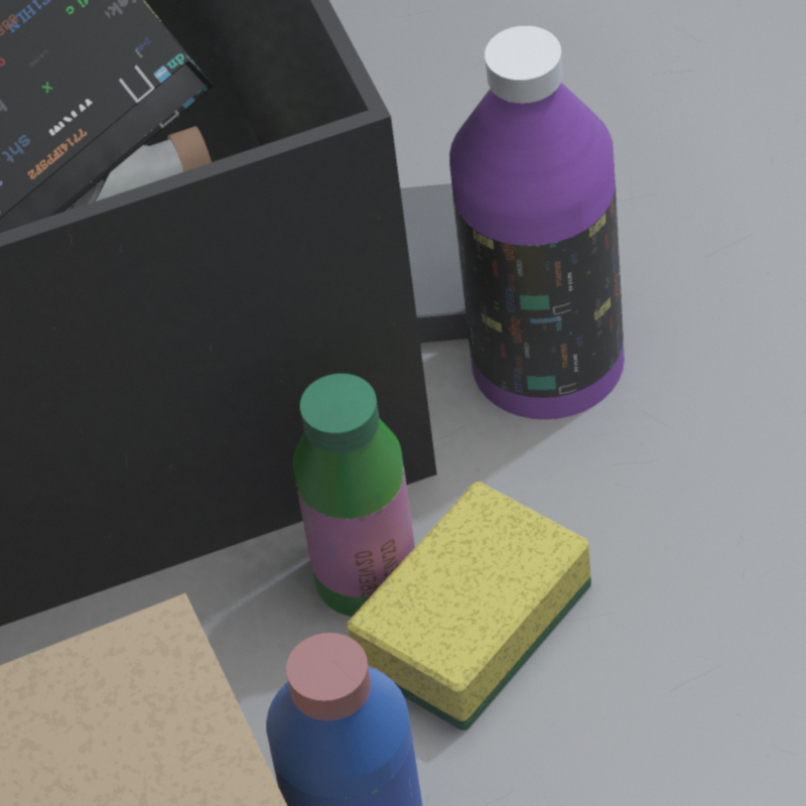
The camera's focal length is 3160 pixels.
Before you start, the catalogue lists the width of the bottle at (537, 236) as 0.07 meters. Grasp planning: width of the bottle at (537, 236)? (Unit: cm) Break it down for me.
True span ≈ 7.0 cm (as stated)
So the width is 7.0 cm.
